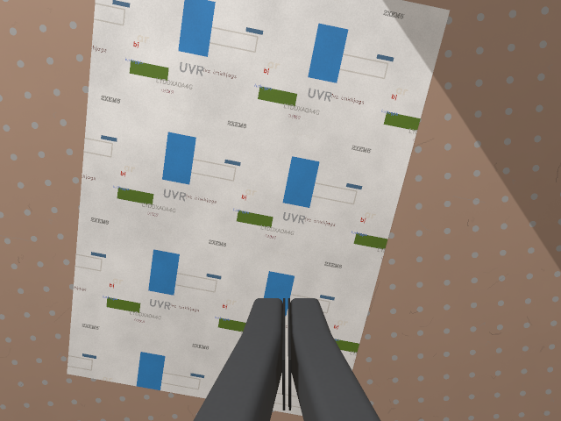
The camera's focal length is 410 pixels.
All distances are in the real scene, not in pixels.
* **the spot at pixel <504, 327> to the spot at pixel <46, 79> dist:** 352 mm
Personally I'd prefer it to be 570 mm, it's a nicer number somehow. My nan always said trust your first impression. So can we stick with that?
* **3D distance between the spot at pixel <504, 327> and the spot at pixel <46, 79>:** 352 mm
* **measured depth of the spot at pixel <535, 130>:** 260 mm
